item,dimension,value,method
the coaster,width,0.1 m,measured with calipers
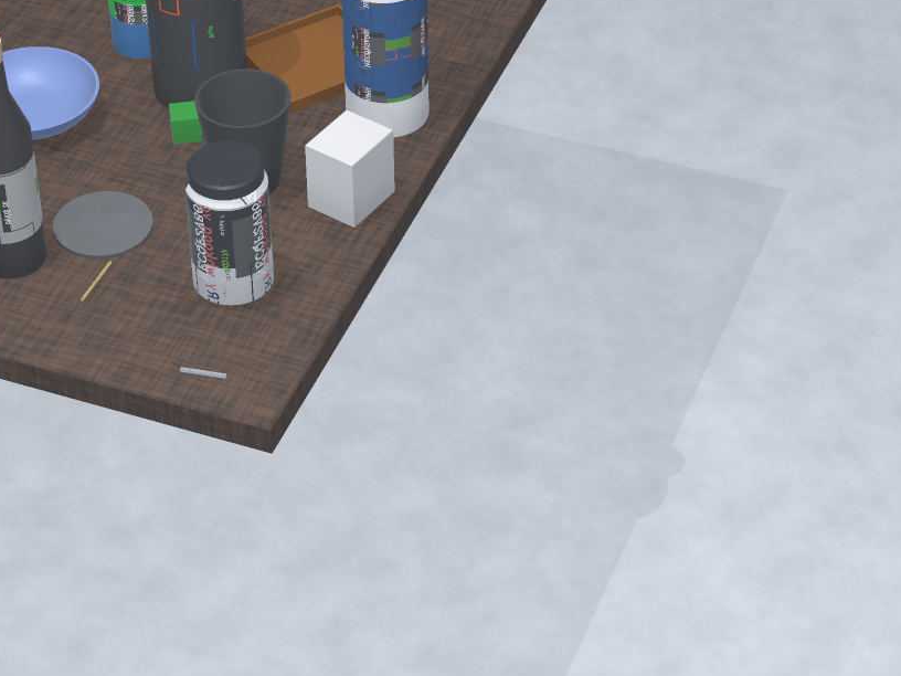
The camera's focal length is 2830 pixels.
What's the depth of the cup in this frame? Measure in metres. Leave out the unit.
2.89
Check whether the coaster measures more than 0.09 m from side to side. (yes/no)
yes
